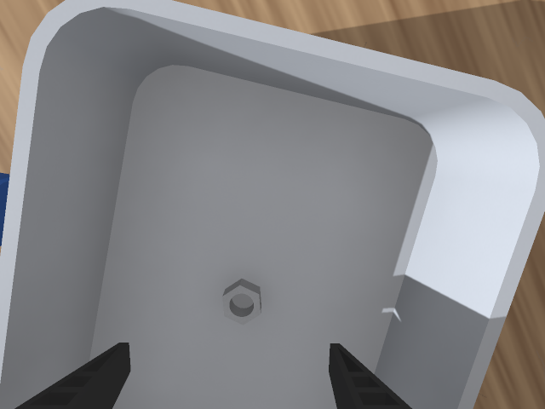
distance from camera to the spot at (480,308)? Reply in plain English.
Its depth is about 0.102 metres.
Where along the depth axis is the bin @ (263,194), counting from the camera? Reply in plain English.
The depth is 0.151 metres.
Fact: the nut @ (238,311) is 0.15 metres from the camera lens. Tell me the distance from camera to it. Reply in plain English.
Depth: 0.15 metres.
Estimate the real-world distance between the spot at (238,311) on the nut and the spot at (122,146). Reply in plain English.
0.085 metres
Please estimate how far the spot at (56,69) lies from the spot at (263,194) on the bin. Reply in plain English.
I get 0.083 metres.
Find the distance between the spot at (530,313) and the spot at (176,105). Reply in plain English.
Straight line: 0.181 metres.
